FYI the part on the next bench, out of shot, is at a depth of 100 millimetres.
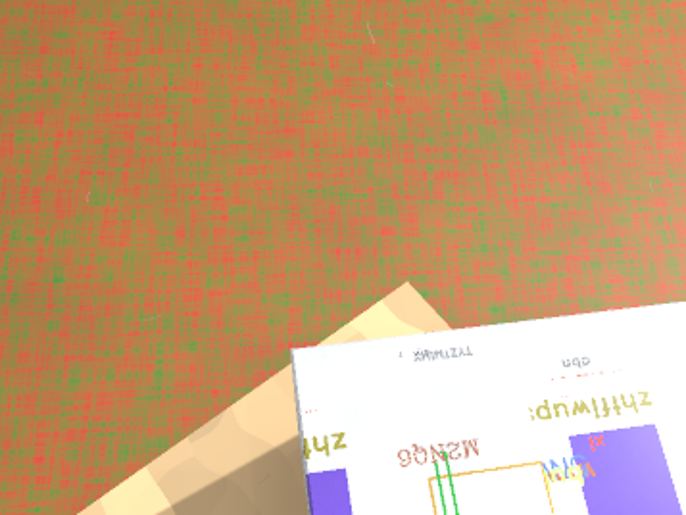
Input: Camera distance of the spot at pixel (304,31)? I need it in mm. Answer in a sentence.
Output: I'd say 442 millimetres.
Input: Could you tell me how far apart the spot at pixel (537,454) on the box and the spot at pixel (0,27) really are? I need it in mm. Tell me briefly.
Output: 332 millimetres
